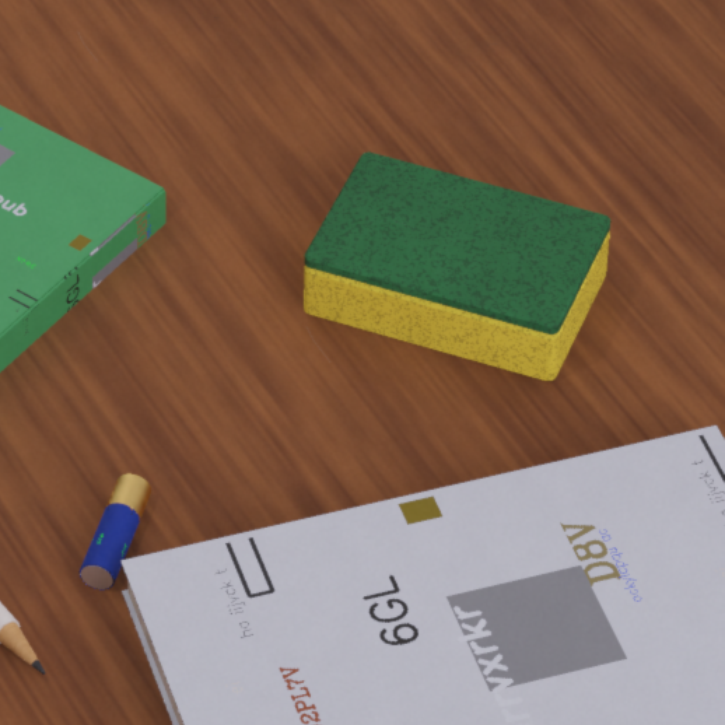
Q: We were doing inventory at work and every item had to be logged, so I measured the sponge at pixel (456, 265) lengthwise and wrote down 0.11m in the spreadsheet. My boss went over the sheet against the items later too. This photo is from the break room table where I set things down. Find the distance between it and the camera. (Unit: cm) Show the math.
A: Actual size = 11.0 cm (from the question)
Edges: (321, 226), (591, 302)
Size in the image = sqrt((591 - 321)**2 + (302 - 226)**2) = 280 px
Focal length ~ 4020 px
Depth = focal length * actual size / size in the image = 4020 * 11.0 / 280 = 157.9 cm
